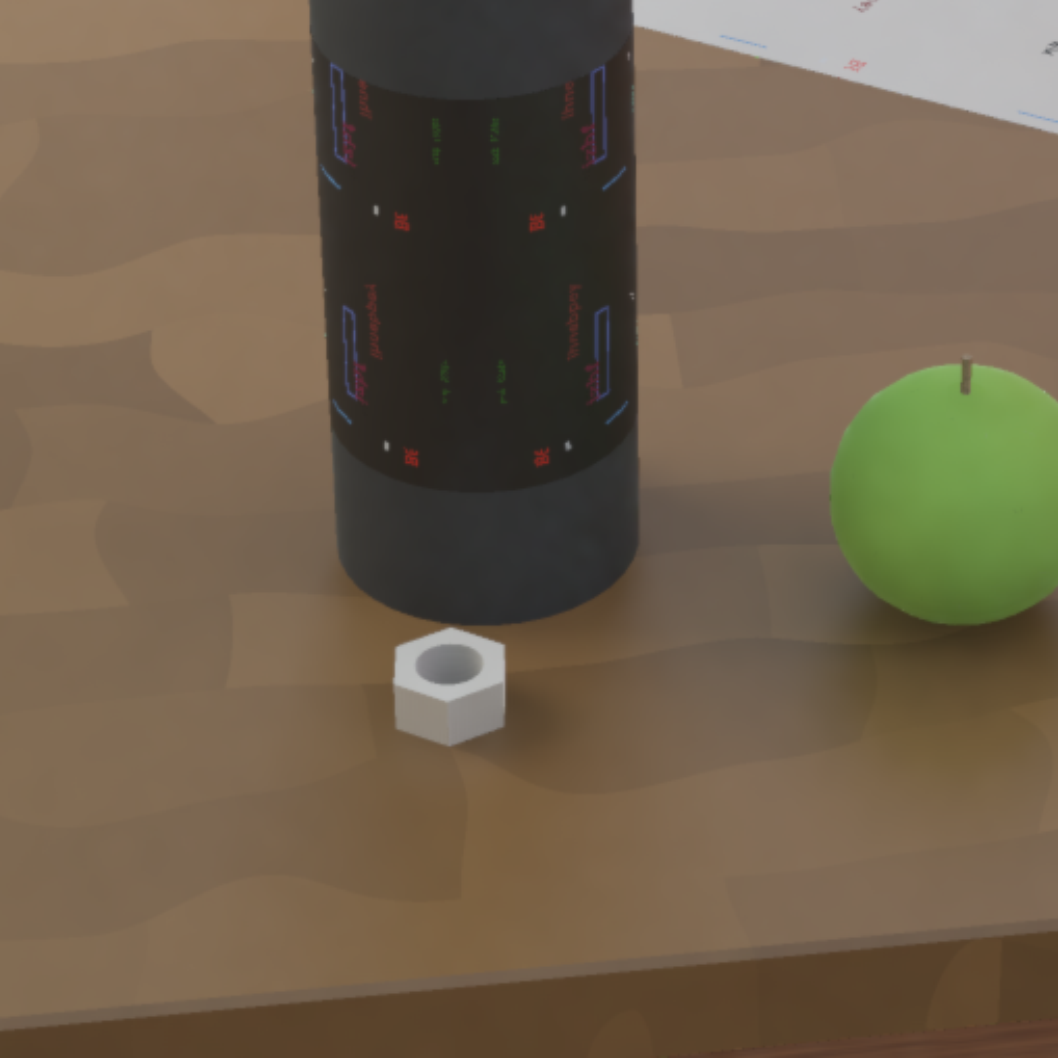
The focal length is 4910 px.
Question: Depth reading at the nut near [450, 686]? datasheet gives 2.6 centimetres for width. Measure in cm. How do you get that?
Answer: Physical span = 2.6 cm (from the question)
Opposite edges: (395, 686), (504, 686)
Span in pixels = 504 − 395 = 109 px
Depth = focal length × physical span / span in pixels = 4910 × 2.6 / 109 = 117.1 cm
